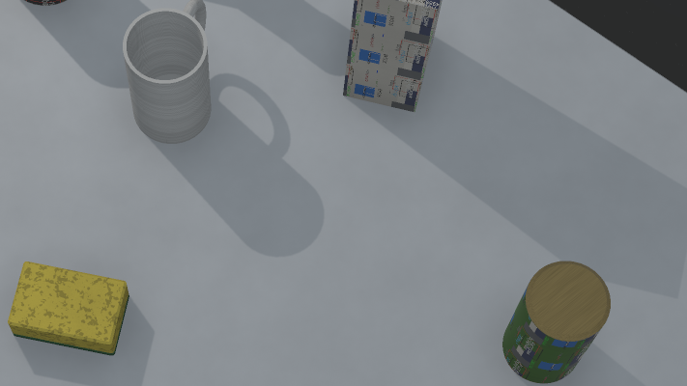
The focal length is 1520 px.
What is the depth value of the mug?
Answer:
4.3 feet
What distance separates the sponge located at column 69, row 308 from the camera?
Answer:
4.1 feet
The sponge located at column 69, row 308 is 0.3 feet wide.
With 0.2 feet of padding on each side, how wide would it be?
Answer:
0.7 feet
